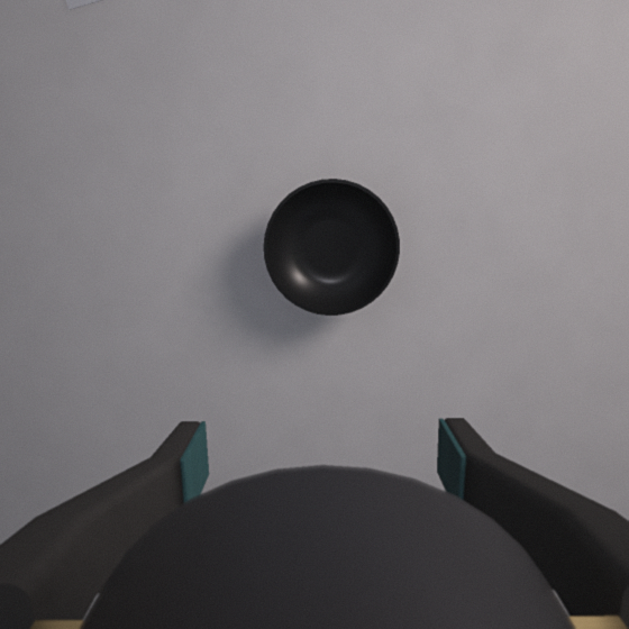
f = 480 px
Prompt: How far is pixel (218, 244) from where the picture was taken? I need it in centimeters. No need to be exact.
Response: 45

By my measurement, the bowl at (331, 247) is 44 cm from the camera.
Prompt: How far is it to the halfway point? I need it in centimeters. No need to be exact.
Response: 22

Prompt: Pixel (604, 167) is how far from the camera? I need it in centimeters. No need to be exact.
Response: 42

